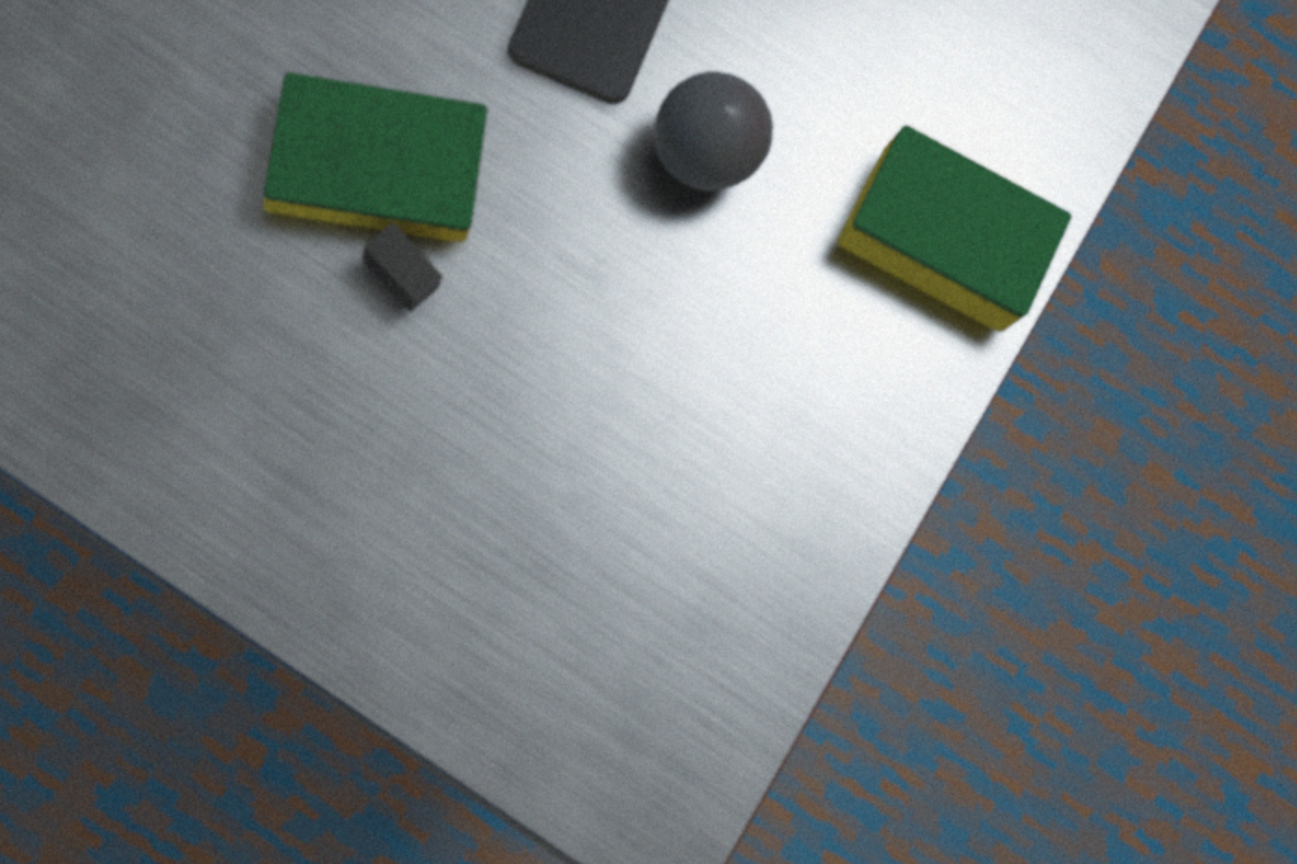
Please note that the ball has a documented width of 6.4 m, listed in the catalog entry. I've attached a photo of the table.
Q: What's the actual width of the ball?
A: 6.4 m can't be right. It looks like about 6.4cm.
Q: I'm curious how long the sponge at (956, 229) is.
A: 11.1cm
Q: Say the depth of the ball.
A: 104.7cm
